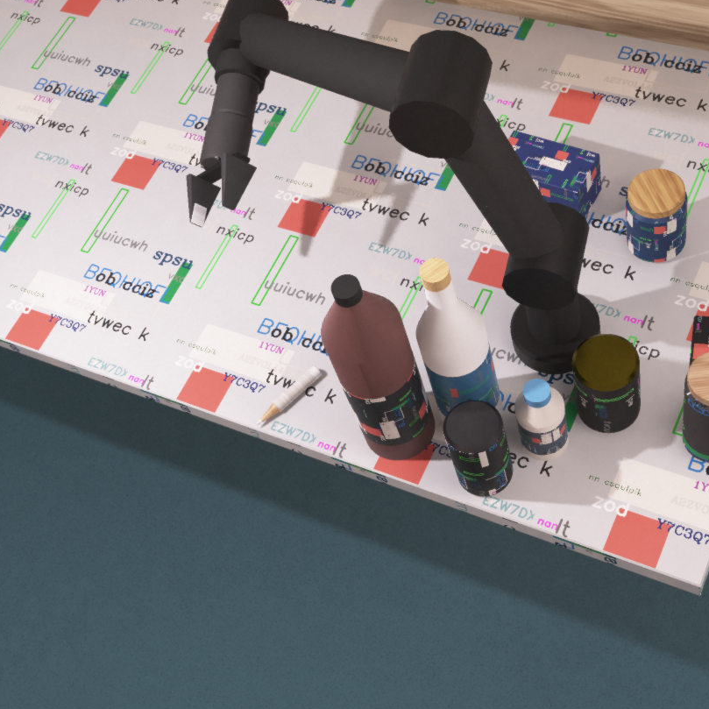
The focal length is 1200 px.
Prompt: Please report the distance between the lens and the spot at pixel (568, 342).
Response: 1.44 metres

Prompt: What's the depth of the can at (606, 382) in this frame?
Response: 1.32 metres

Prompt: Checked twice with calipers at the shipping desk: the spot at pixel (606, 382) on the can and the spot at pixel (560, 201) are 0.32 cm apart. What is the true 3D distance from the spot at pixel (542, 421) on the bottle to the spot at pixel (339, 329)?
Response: 0.26 metres

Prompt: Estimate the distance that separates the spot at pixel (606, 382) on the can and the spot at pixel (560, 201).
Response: It looks closer to 0.32 metres, so I'd double-check that 0.32 cm.

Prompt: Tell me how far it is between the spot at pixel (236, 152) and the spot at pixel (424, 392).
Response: 0.36 metres

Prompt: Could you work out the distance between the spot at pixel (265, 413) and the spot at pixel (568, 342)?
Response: 0.38 metres

